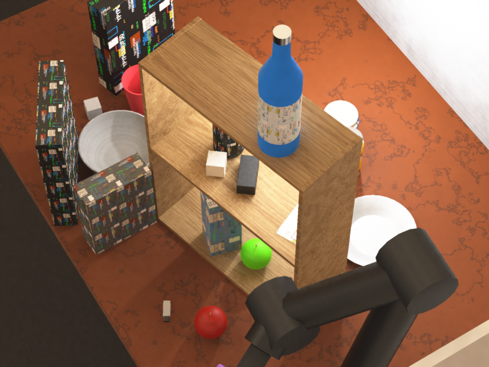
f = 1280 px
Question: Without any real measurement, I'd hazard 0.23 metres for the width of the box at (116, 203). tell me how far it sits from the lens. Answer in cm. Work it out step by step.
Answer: Physical size ≈ 17.8 cm
Opposite edges: (80, 222), (152, 185)
Apparent size = sqrt((152 - 80)^2 + (222 - 185)^2) = 81 px
Depth = focal length * physical size / apparent size = 1280 * 17.8 / 81 = 281.3 cm
